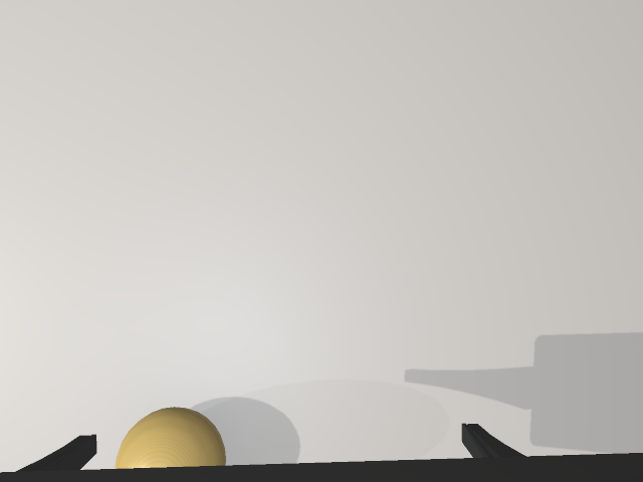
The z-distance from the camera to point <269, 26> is 26 centimetres.
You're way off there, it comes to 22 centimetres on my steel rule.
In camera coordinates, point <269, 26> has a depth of 22 centimetres.
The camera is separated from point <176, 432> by 17.4 centimetres.
